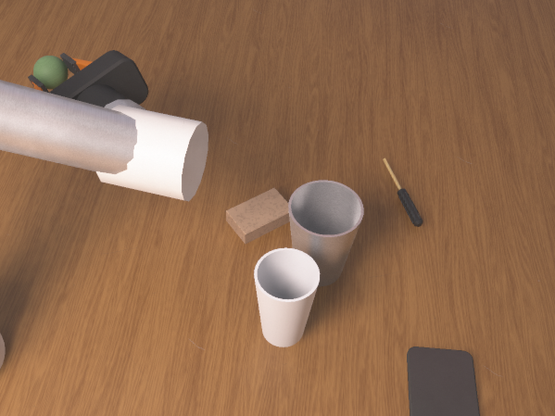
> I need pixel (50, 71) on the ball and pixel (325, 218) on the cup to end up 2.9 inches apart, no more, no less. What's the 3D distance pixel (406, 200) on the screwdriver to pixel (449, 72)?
12.4 inches
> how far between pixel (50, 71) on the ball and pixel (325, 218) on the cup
14.5 inches
